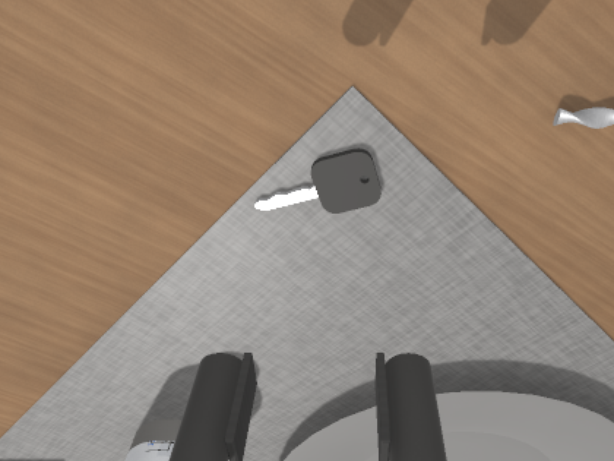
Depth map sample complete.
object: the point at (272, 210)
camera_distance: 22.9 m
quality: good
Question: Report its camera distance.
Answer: Roughly 22.9cm. The 22.9 m figure must have the wrong number or unit.

